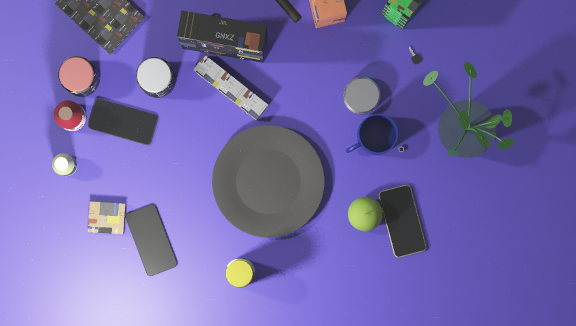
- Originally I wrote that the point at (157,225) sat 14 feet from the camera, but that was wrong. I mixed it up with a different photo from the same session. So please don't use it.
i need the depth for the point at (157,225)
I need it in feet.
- It's about 15.9 feet away.
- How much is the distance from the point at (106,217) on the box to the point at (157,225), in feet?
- About 0.4 feet.
